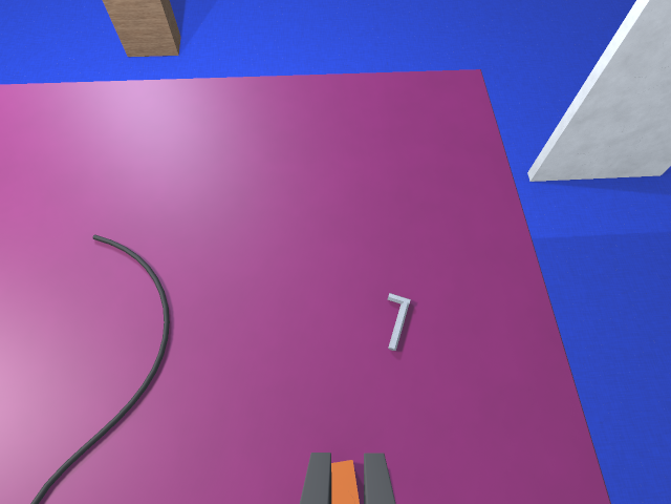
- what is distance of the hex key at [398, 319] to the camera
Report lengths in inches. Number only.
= 17.4
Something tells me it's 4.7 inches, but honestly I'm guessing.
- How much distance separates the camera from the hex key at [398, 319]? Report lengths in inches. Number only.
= 17.4
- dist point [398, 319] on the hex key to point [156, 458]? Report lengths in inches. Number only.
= 9.5
